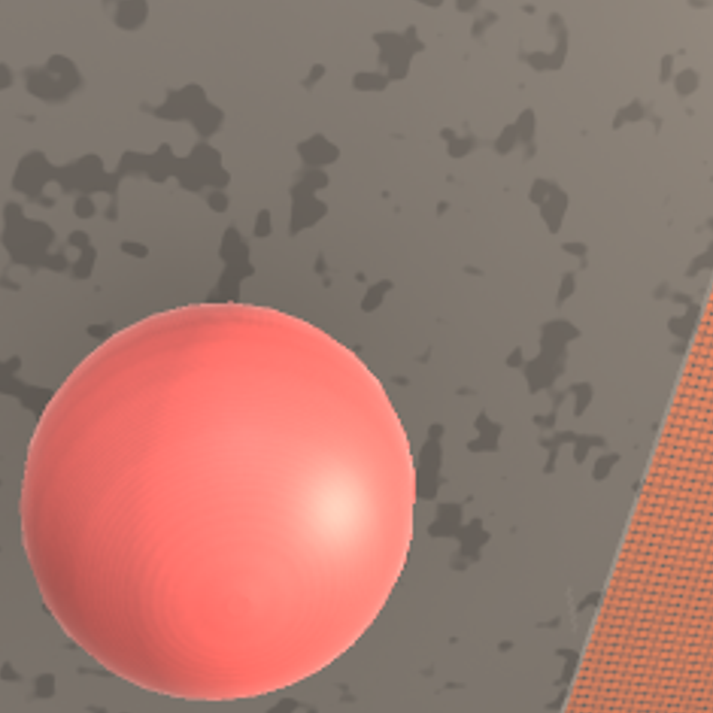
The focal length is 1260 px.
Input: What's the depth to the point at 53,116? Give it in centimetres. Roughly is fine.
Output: 15
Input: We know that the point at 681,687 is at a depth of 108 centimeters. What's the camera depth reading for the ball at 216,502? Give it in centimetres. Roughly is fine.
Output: 12
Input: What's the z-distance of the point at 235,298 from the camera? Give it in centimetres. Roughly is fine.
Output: 16
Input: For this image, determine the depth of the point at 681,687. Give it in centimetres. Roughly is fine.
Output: 108
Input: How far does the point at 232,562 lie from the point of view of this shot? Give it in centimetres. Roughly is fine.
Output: 13
